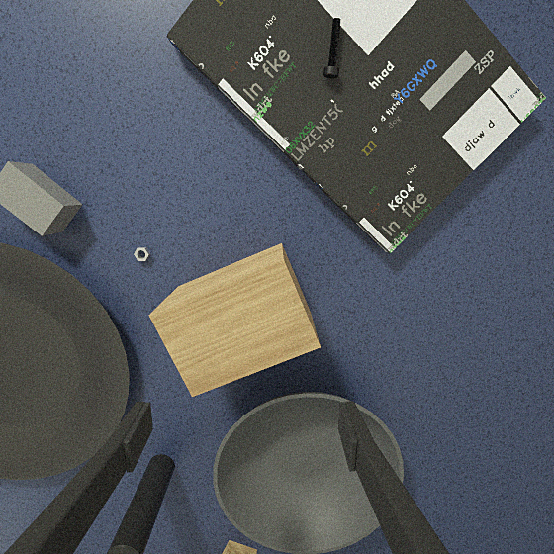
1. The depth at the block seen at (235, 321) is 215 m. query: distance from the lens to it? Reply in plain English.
That 215 m doesn't fit this picture. I'd estimate 215 mm.
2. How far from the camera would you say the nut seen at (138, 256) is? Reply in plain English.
The depth is 269 mm.
